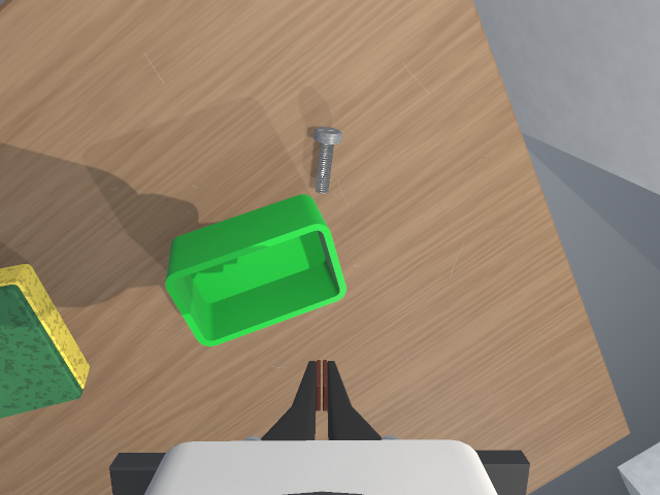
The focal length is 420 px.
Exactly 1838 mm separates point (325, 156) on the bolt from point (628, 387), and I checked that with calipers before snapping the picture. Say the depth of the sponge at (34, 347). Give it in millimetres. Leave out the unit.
170

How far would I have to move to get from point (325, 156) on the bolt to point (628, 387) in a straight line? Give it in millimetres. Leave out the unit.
1838

